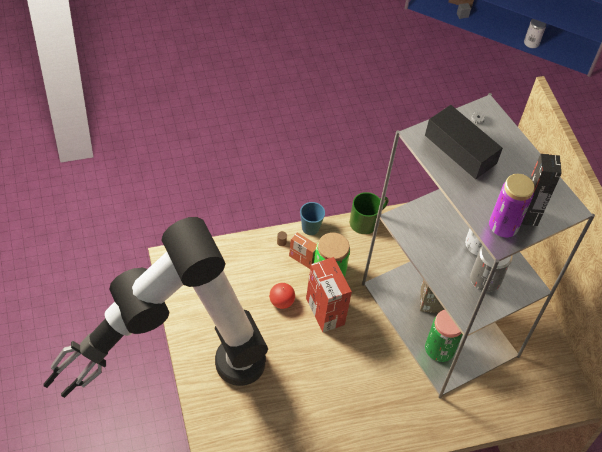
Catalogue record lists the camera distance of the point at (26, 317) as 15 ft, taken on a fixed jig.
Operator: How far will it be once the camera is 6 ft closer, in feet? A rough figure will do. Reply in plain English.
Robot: It works out to 9 ft.
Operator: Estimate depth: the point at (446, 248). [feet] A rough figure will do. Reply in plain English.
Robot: Relative to the camera, the point at (446, 248) sits at a depth of 10 ft.
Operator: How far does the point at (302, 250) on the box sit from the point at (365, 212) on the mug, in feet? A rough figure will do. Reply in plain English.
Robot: The point at (365, 212) on the mug and the point at (302, 250) on the box are 1 ft apart.
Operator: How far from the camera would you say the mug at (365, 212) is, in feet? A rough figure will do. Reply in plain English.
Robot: The camera is separated from the mug at (365, 212) by 12 ft.
